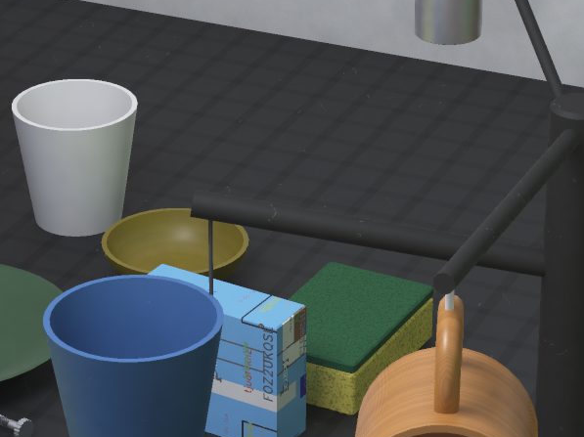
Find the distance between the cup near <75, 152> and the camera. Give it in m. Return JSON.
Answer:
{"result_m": 1.61}
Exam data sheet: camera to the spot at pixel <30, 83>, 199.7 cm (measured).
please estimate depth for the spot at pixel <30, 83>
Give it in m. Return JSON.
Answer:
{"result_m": 1.997}
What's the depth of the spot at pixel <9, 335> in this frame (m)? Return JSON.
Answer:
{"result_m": 1.649}
